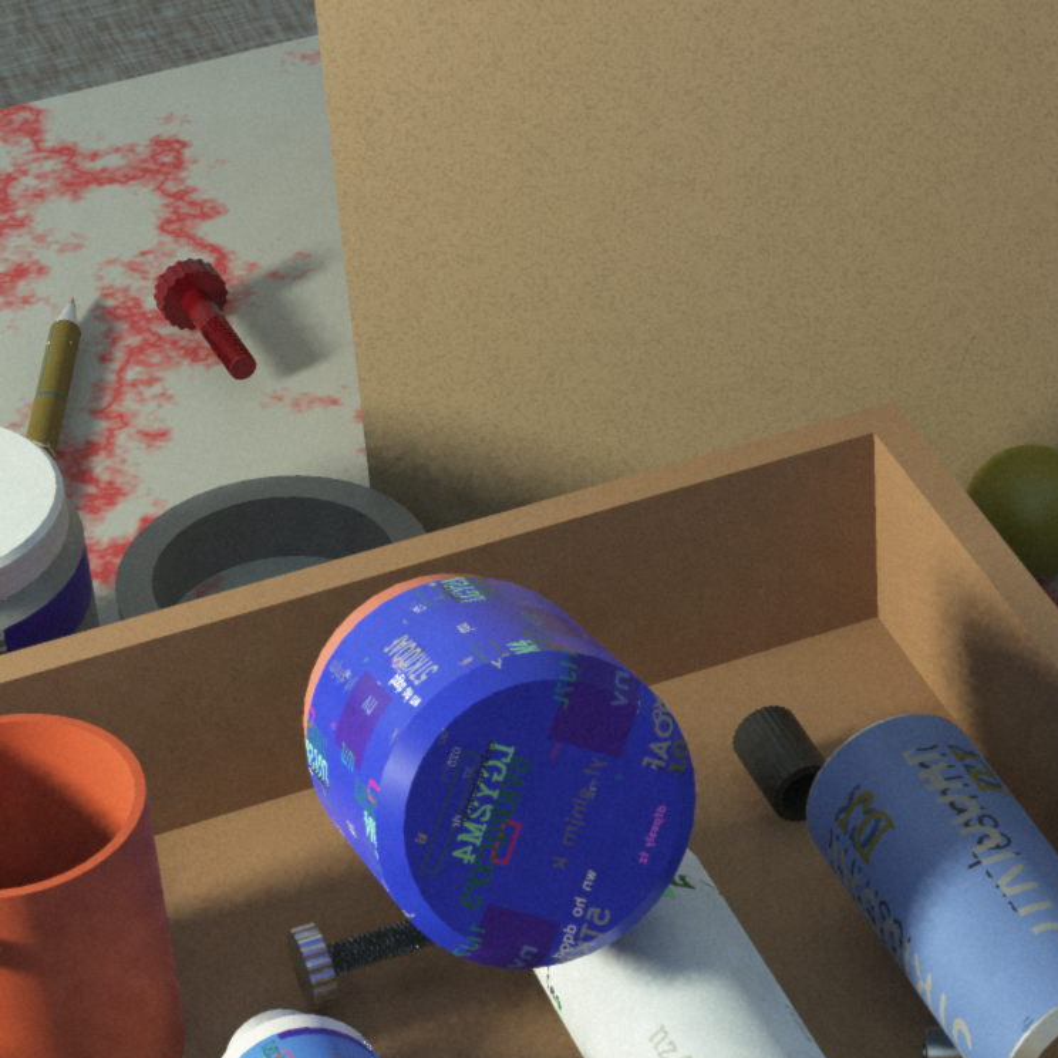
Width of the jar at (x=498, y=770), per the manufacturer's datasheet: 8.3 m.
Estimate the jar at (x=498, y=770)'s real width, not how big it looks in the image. 8.3 m can't be right. It looks like about 8.3 cm.
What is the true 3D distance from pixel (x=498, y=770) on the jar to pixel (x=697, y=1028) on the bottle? 8.9 cm
